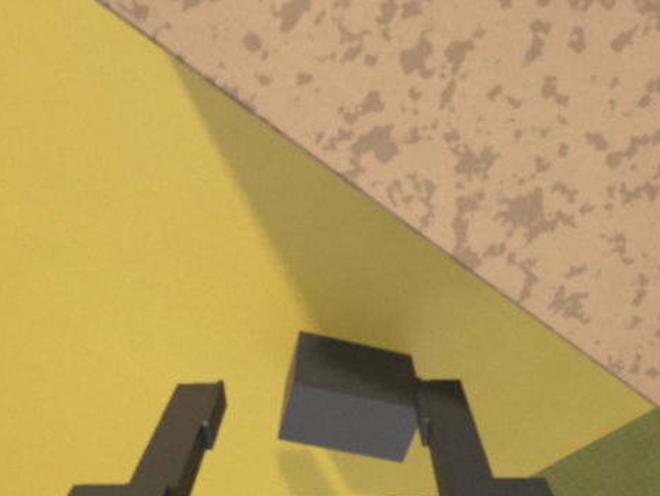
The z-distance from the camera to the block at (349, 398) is 16 centimeters.
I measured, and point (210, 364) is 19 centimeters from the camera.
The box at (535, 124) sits 7 centimeters from the camera.
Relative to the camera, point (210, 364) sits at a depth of 19 centimeters.
